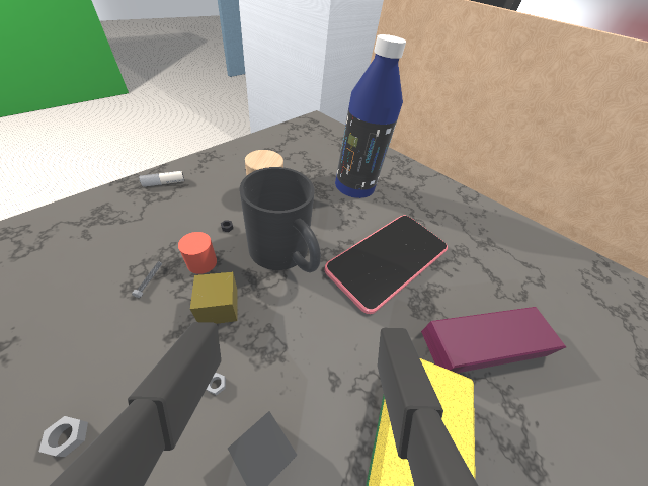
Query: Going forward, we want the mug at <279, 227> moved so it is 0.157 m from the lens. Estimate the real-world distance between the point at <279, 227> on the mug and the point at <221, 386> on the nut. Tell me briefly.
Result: About 0.135 m, straight-line.
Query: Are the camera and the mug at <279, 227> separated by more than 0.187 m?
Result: Yep.
